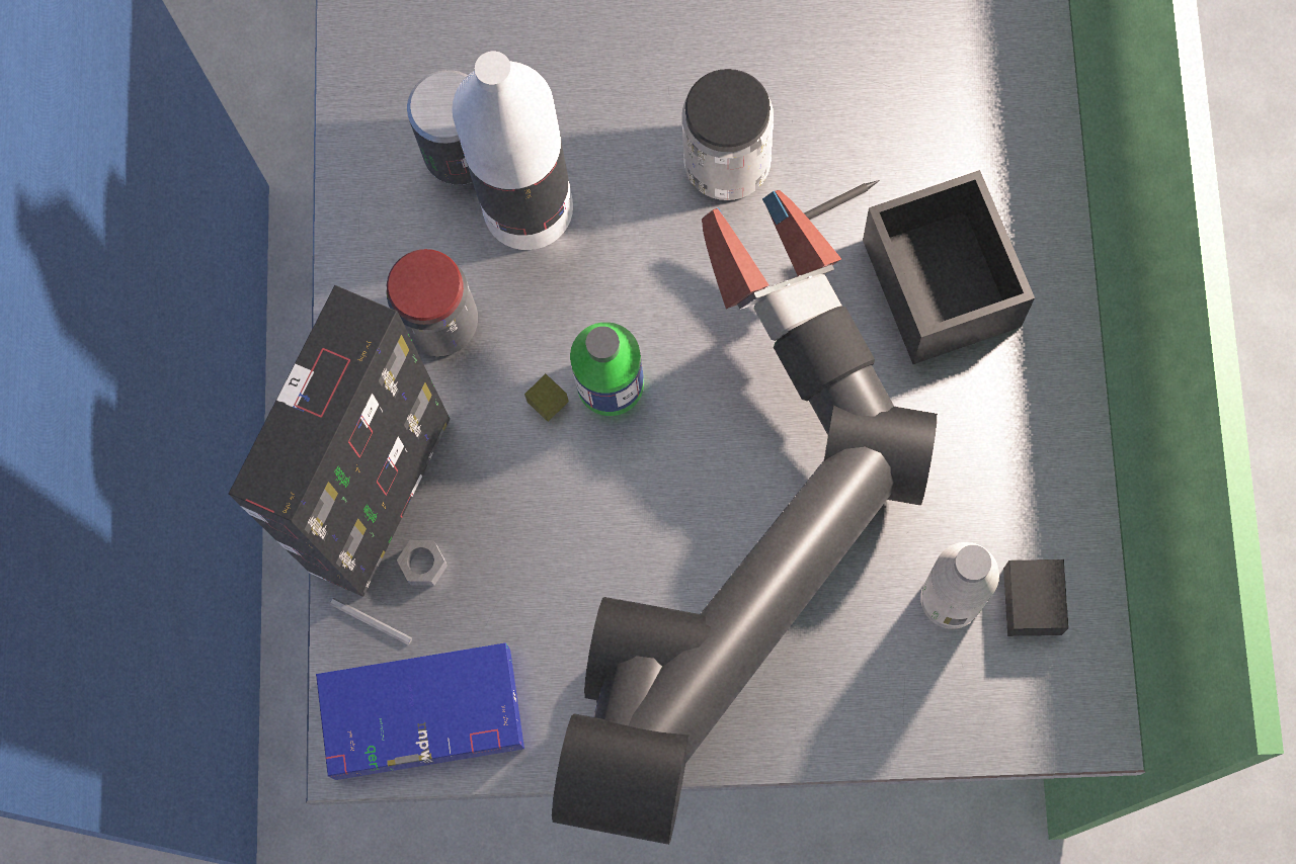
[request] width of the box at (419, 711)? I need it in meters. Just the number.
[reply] 0.09
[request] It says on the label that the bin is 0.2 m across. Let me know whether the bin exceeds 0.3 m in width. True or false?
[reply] false
